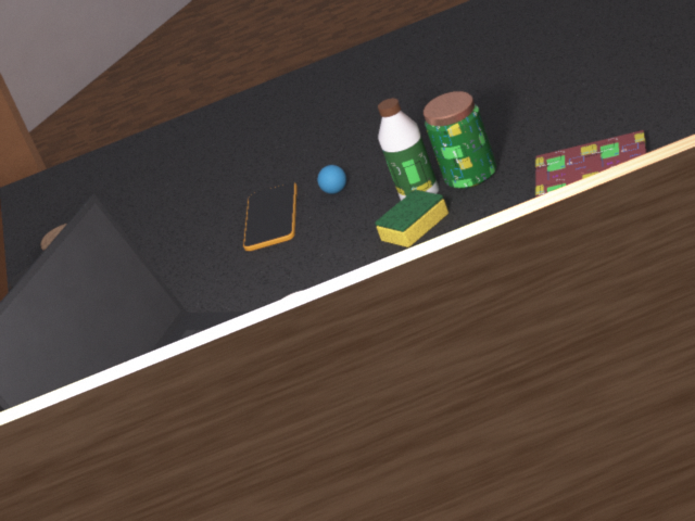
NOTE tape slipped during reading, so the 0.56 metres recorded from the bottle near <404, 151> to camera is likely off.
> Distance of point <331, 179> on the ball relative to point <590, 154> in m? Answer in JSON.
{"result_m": 0.39}
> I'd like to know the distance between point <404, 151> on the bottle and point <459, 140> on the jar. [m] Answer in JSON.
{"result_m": 0.08}
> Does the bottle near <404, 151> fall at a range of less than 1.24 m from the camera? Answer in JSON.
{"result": false}
